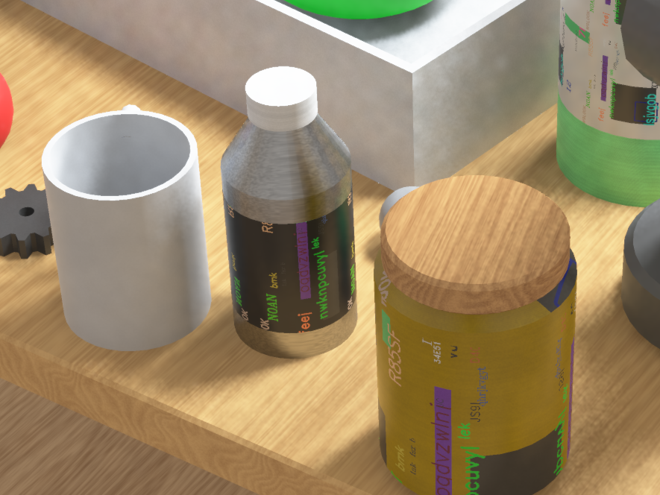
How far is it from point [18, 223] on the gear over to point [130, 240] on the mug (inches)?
about 4.6 inches
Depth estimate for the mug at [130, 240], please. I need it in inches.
about 36.8 inches
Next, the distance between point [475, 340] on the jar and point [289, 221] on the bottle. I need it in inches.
about 5 inches
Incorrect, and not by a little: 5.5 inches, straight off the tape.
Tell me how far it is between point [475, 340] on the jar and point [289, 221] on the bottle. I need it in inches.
5.5 inches
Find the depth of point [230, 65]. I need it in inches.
about 47.6 inches
